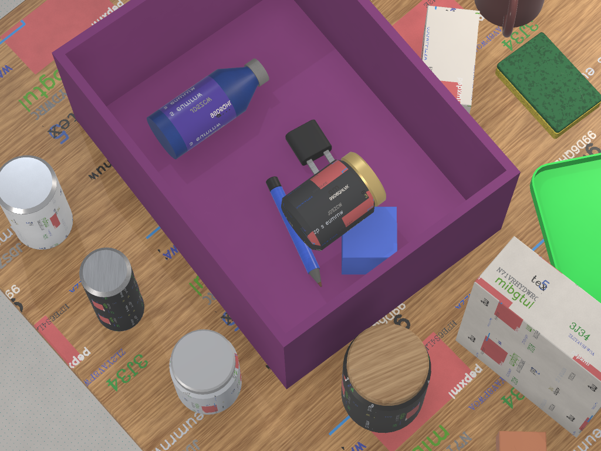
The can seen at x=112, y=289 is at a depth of 5 feet.
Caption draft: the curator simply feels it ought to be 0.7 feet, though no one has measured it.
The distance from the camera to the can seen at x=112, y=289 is 5 feet.
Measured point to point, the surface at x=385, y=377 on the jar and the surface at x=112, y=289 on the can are 0.9 feet apart.
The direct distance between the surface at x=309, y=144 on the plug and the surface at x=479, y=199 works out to 0.8 feet.
